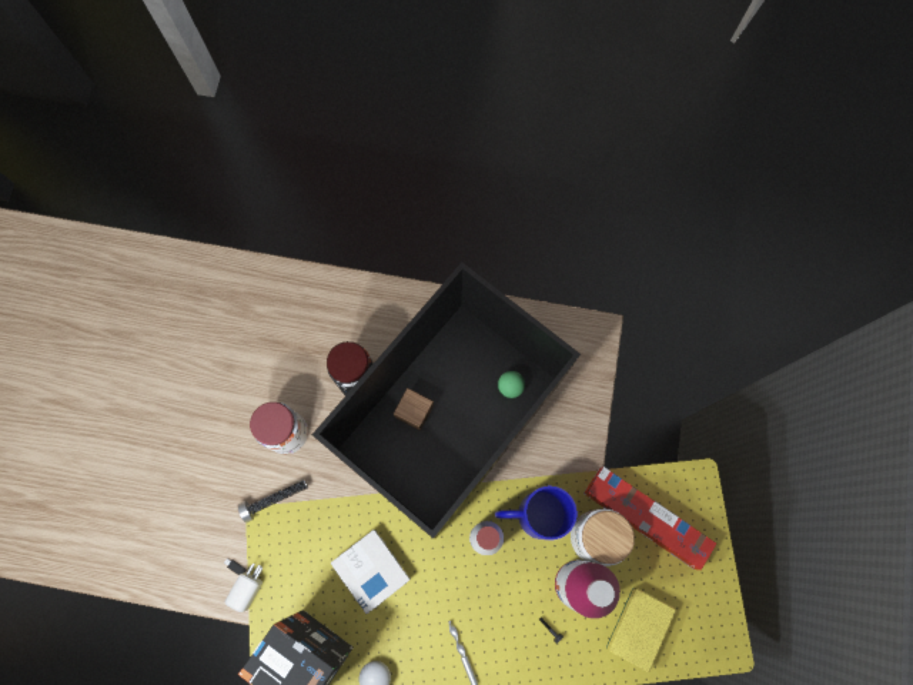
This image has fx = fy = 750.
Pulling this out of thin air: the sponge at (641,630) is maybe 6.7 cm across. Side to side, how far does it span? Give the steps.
Distance from the camera ≈ 103.0 cm
Edges: (618, 619), (662, 639)
Size in pixels = √((662 - 618)² + (639 - 619)²) = 48 px
Real size = distance from the camera · size in pixels / focal length = 103.0 · 48 / 750 = 6.6 cm
